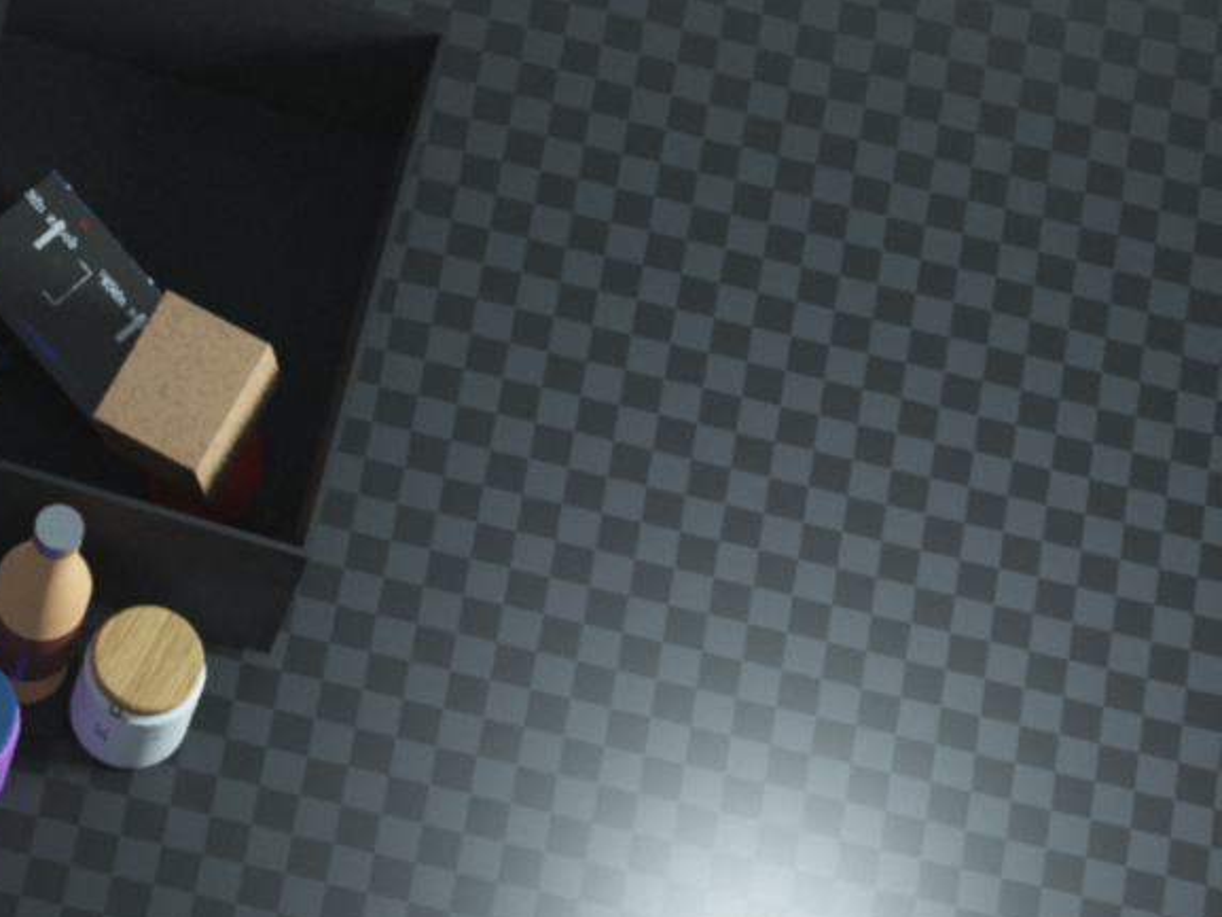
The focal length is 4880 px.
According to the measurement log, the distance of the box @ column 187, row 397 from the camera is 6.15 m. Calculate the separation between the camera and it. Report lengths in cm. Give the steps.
Depth = 615.0 cm, as given
No estimate is needed, so the answer is 615.0 cm.
